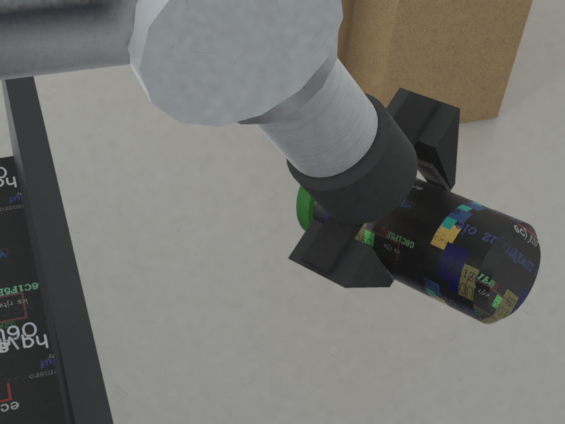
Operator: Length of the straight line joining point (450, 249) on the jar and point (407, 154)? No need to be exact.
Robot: 7 centimeters.
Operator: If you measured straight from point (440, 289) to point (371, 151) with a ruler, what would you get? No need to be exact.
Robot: 11 centimeters.
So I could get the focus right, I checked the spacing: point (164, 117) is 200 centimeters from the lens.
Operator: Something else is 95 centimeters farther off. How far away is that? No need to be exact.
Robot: 295 centimeters.
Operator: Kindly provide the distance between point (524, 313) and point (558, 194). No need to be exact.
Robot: 28 centimeters.
